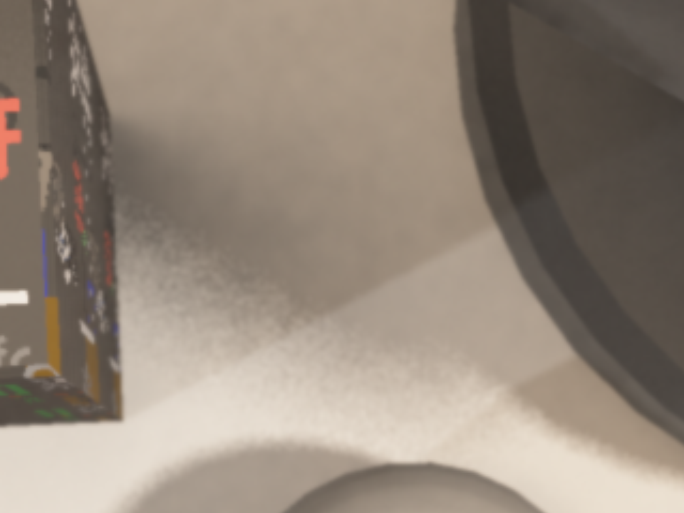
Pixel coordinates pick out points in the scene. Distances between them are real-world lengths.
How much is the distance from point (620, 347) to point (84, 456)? 6.8 centimeters
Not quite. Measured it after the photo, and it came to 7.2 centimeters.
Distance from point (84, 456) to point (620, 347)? 7.2 centimeters
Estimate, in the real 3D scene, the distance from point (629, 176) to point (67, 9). 11.8 centimeters
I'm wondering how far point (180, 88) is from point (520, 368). 5.4 centimeters
